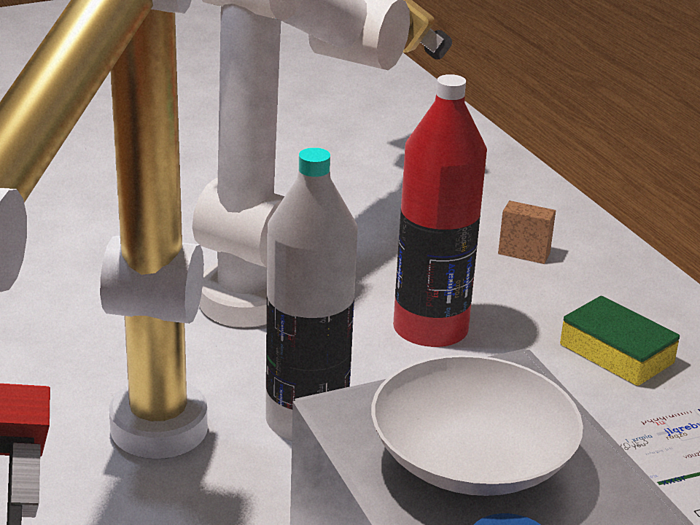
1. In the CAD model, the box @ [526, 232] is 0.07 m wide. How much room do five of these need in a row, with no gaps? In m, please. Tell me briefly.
Going by the figure you gave, it's 0.35 m.
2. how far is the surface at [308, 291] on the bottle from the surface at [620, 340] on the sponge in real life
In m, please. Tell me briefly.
Straight line: 0.44 m.
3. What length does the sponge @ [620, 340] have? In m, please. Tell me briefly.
It's 0.14 m long.
